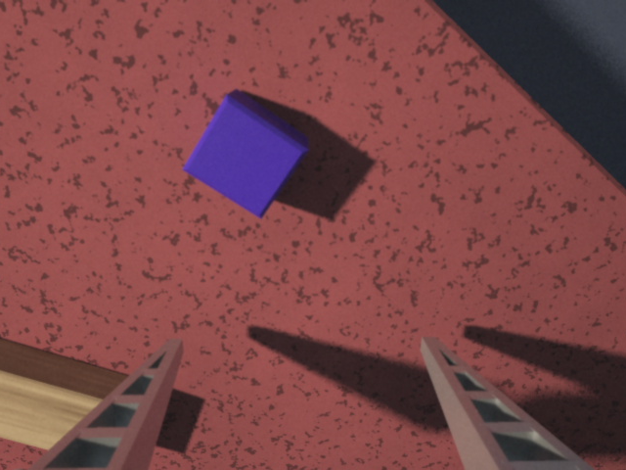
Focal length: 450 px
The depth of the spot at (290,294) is 6.8 in.
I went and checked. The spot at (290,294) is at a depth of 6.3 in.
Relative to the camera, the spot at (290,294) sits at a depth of 6.3 in.
